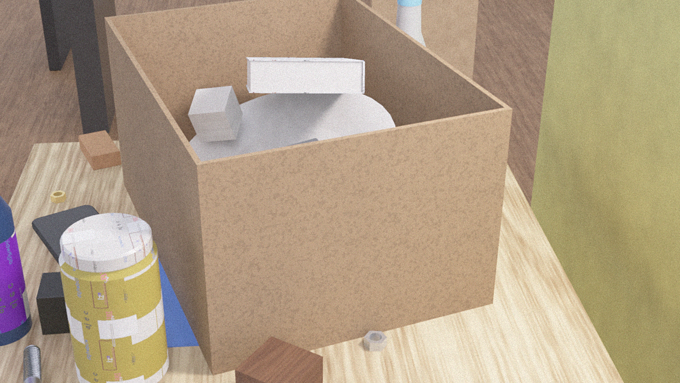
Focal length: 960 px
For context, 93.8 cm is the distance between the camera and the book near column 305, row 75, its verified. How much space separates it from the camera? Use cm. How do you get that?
Depth ~ 93.8 cm (from the question)
So the depth is 93.8 cm.
